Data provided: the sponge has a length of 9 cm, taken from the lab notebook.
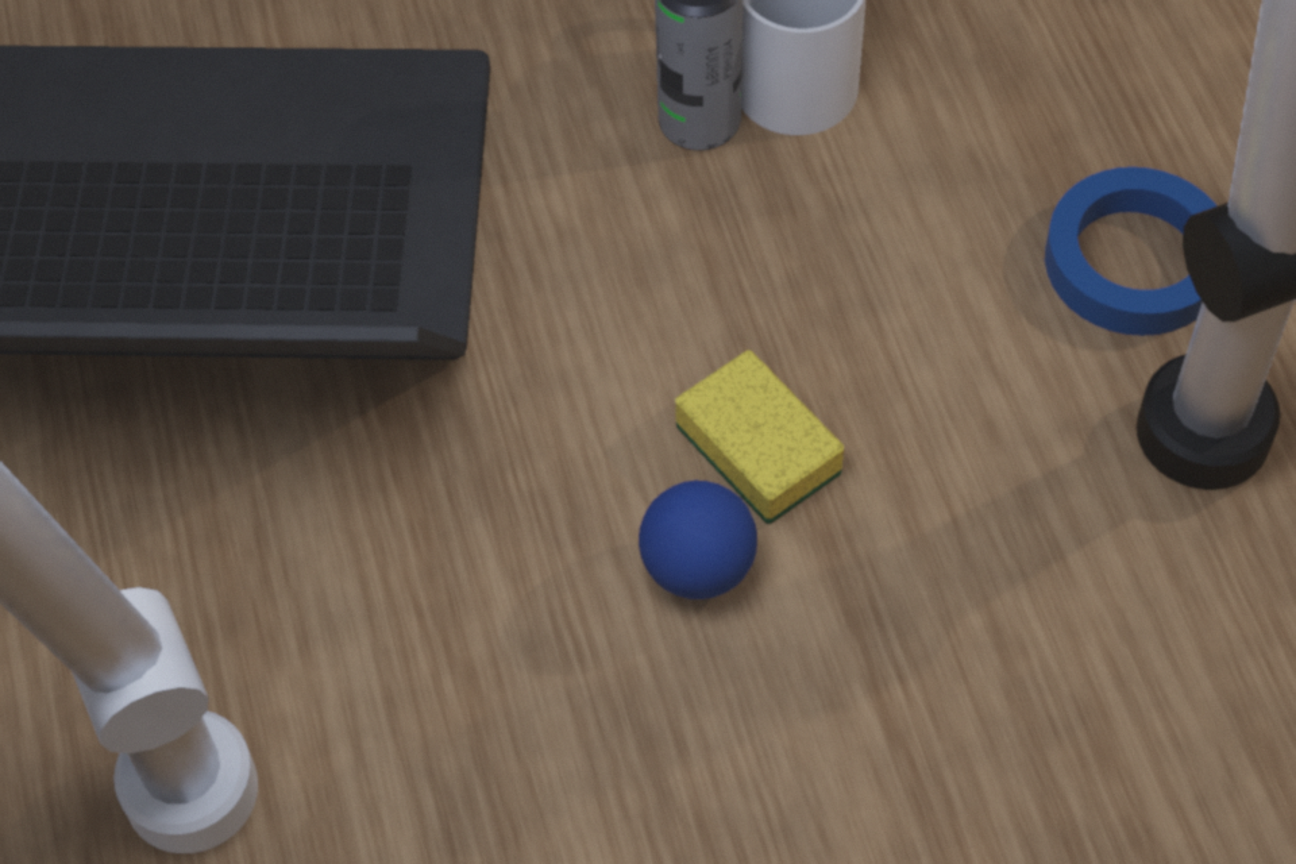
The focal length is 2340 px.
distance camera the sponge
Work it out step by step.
True size = 9.0 cm (your figure)
Edges: (705, 378), (813, 493)
Size in pixels = √((813 - 705)² + (493 - 378)²) = 158 px
Distance = focal length × true size / size in pixels = 2340 × 9.0 / 158 = 133.3 cm
